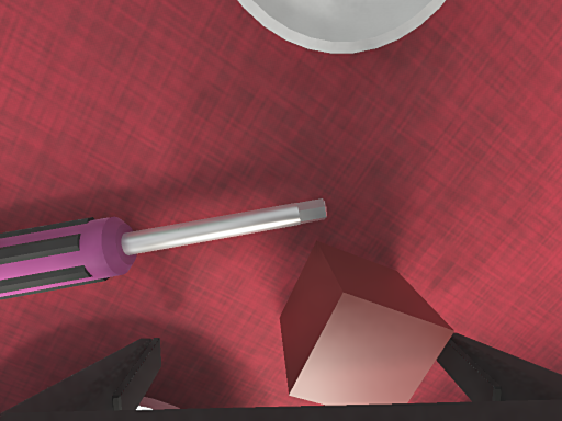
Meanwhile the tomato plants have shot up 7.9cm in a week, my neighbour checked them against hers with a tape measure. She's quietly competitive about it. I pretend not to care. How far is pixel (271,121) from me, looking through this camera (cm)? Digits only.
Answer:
10.9
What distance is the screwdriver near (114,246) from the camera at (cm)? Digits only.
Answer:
9.8
